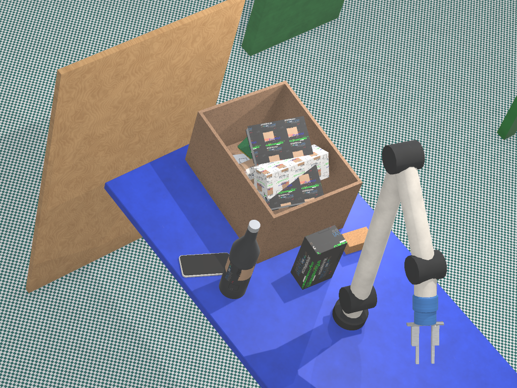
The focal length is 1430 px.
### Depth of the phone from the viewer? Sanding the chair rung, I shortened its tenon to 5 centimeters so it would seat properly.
approx. 396 centimeters

